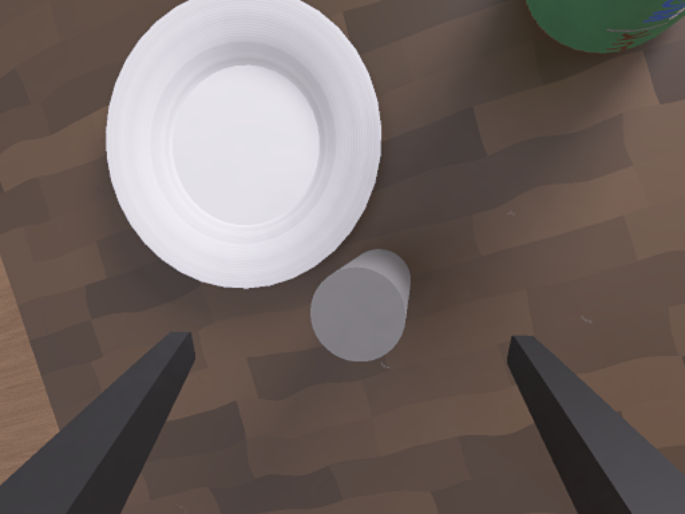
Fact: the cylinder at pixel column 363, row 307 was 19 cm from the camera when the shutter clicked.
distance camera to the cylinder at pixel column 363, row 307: 19 cm
